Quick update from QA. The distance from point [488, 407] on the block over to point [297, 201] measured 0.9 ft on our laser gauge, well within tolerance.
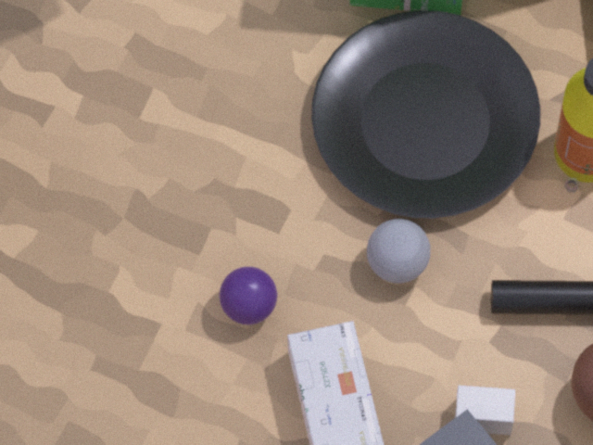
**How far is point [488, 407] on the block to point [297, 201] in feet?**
0.9 ft

